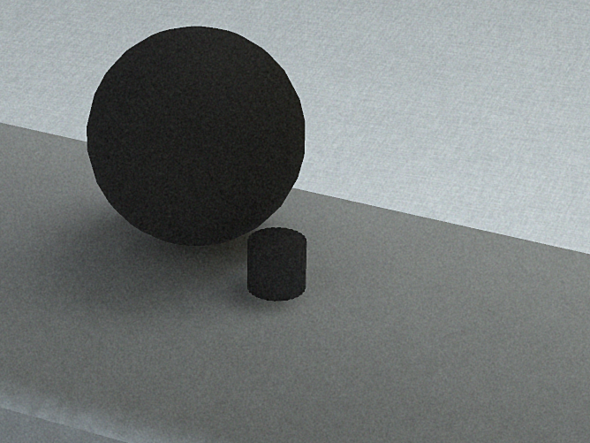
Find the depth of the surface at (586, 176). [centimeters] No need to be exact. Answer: 130 cm
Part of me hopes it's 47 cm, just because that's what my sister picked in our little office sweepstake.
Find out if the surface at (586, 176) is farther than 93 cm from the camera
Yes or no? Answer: yes
